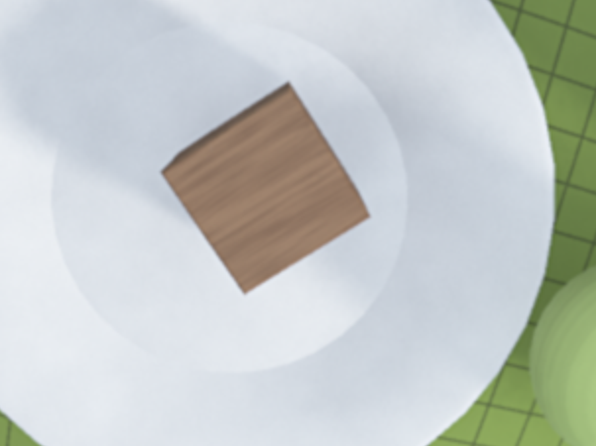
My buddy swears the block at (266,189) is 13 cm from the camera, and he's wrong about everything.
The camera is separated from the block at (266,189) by 20.9 cm.
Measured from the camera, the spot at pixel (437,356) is 25.2 cm away.
